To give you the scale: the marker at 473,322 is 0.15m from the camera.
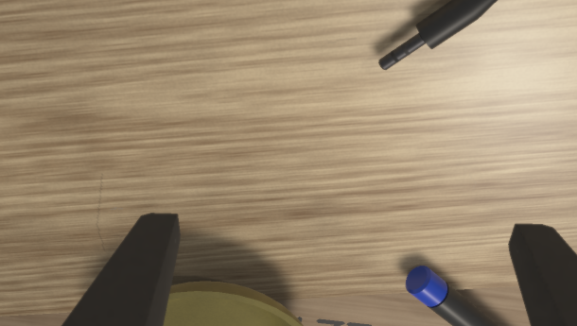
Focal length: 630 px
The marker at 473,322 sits 0.15m from the camera.
